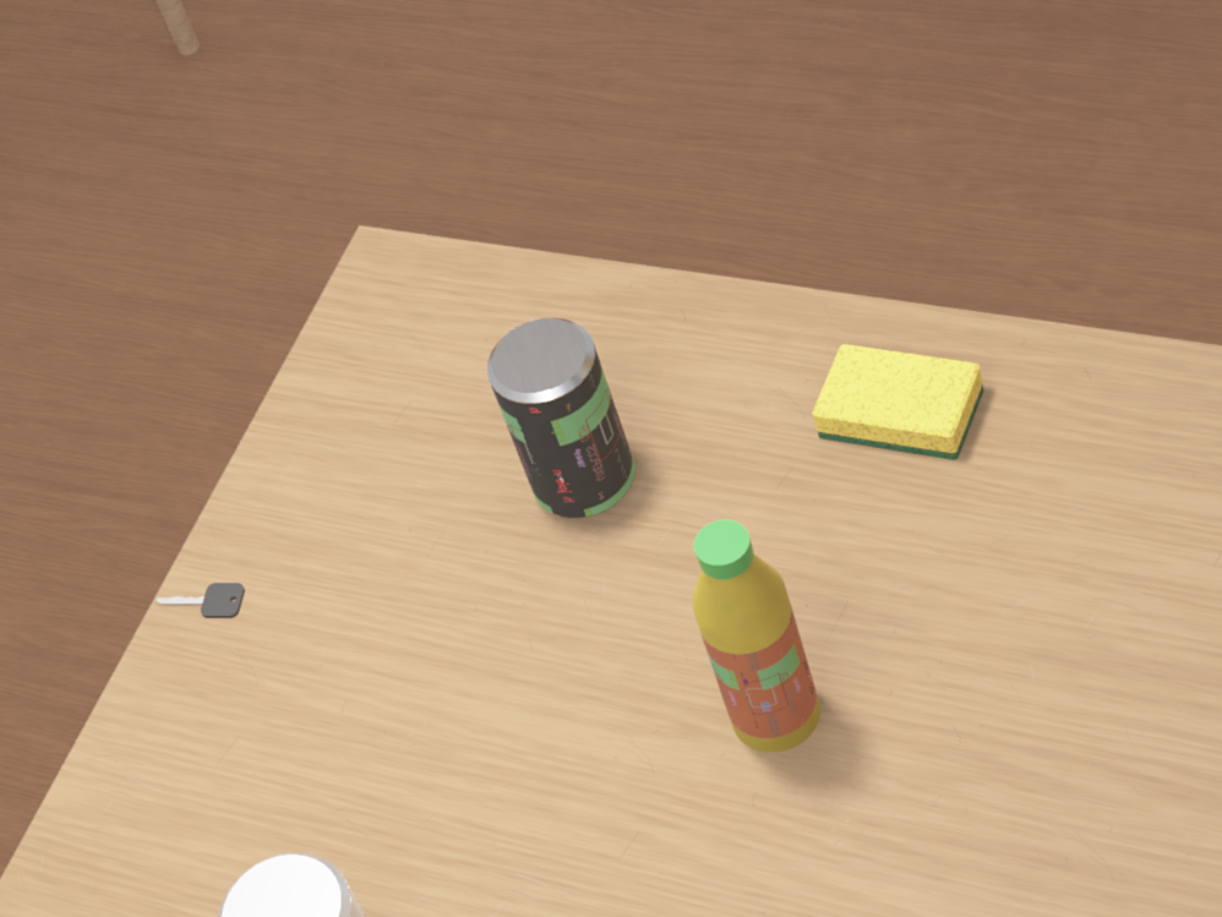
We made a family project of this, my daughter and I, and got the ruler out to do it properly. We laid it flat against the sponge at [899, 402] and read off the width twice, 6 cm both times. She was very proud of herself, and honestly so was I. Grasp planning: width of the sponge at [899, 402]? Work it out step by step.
Physical span ≈ 6.0 cm, as given
Answer: 6.0 cm
